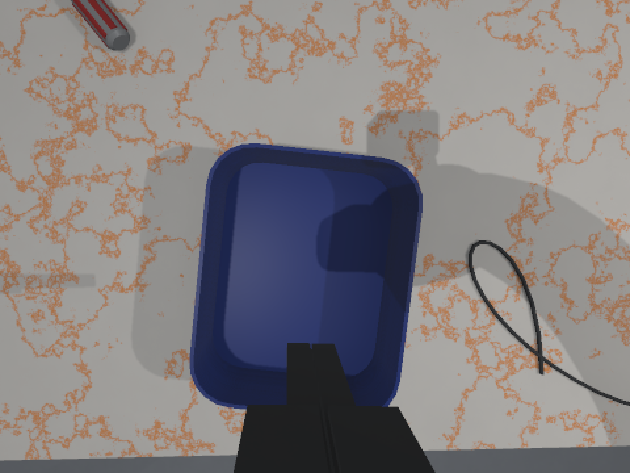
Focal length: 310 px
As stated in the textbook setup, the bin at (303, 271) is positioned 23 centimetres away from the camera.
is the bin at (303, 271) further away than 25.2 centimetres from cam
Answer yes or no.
no

